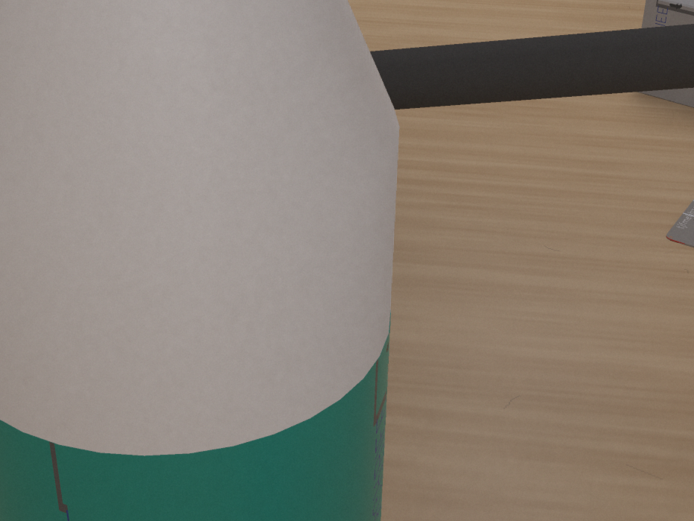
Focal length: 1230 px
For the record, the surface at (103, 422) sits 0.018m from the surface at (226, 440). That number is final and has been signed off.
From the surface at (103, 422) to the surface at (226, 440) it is 0.018m.
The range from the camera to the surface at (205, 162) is 0.159m.
